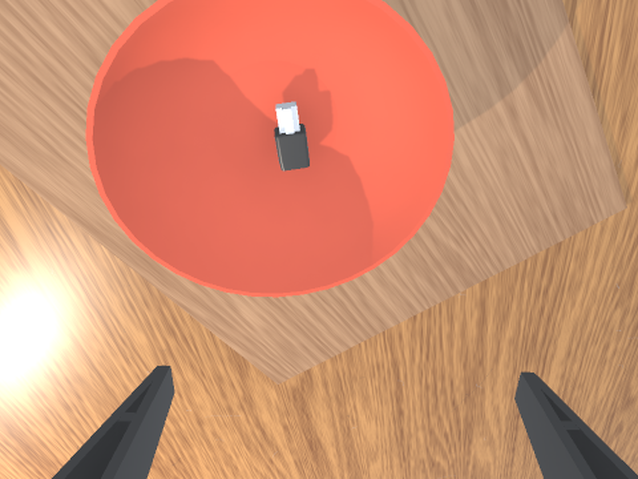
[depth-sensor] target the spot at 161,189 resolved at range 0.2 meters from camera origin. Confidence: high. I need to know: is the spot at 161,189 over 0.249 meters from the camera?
nope
